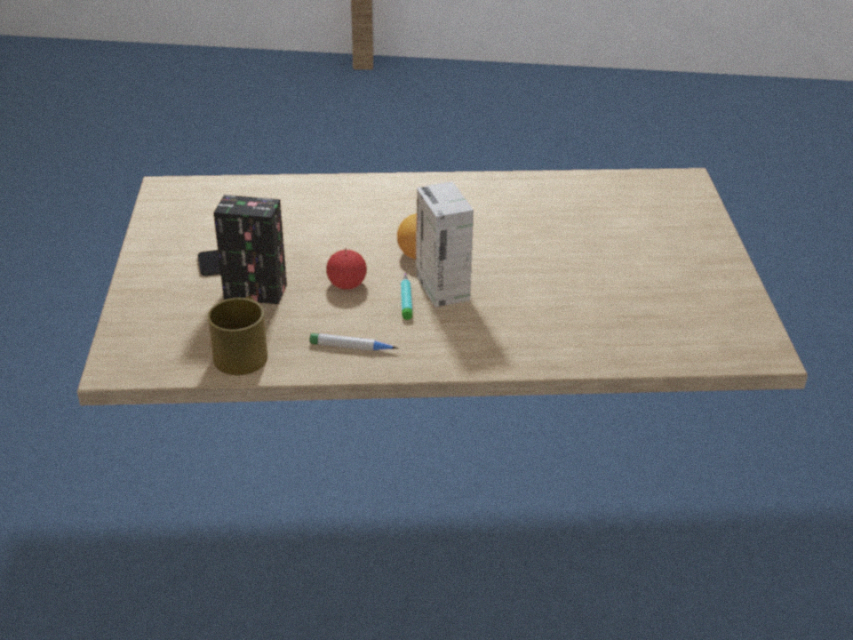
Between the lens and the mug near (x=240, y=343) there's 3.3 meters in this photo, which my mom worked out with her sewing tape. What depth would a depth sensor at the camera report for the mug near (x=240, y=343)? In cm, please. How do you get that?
Distance = 330.0 cm, as given
There's nothing to calculate: the depth is 330.0 cm.
